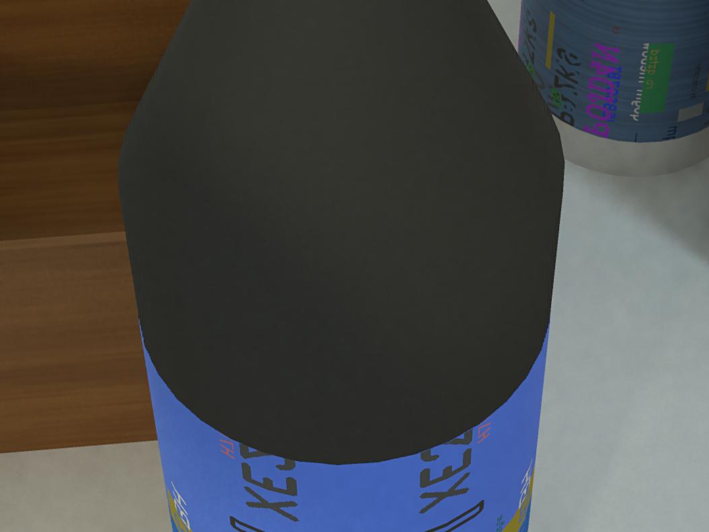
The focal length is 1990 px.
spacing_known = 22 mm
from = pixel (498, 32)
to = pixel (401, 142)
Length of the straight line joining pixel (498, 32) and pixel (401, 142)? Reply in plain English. A string stretched from pixel (498, 32) to pixel (401, 142) would measure 22 mm.
